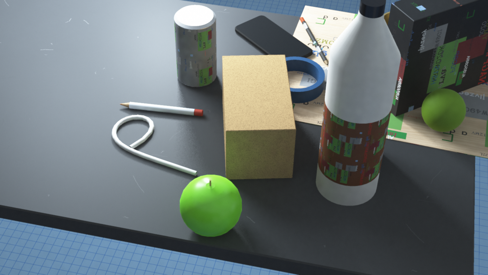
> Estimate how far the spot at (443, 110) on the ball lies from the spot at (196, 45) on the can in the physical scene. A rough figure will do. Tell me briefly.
About 39cm, straight-line.
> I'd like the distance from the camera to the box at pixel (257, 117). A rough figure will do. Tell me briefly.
Maybe 108cm.
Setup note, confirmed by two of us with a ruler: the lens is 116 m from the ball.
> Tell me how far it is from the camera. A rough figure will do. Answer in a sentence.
That 116 m doesn't fit this picture. I'd estimate 116cm.
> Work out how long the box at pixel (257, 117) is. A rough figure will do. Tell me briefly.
around 19cm
